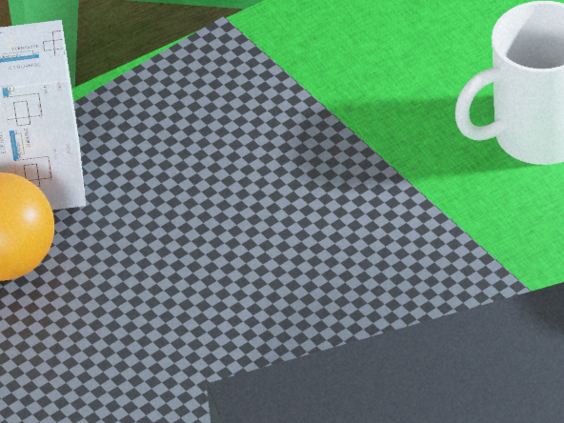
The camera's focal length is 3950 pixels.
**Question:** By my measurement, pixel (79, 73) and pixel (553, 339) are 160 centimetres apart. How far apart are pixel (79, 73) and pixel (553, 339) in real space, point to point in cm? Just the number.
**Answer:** 160

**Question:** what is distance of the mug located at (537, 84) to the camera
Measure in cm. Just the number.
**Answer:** 273

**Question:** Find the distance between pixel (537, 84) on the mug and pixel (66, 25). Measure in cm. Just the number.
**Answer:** 136

